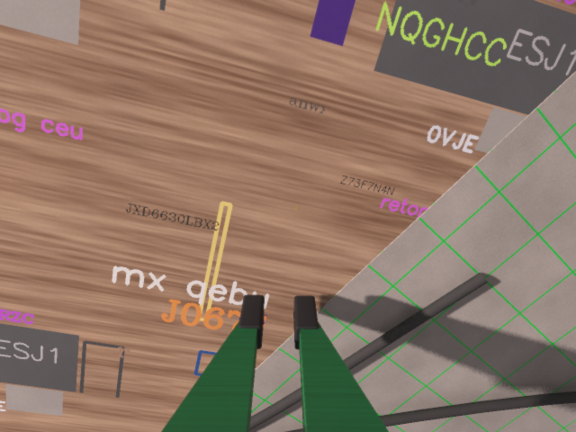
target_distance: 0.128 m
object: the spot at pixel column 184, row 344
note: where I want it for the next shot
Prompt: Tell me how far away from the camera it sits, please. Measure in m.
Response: The range from the camera to the spot at pixel column 184, row 344 is 0.198 meters.

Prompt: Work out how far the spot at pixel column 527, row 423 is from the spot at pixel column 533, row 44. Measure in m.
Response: A straight line from the spot at pixel column 527, row 423 to the spot at pixel column 533, row 44 would be 0.23 meters long.

